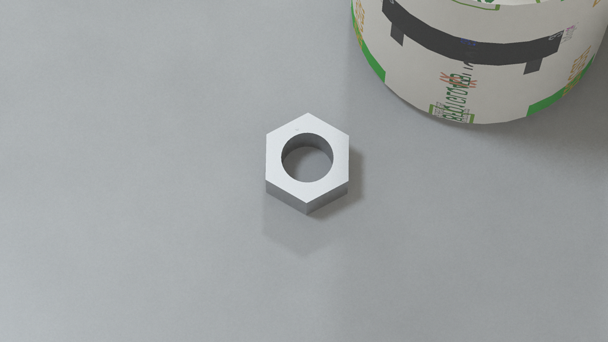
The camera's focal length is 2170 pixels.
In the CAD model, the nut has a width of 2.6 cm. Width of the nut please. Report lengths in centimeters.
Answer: 2.6 cm
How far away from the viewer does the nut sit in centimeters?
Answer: 69.1 cm
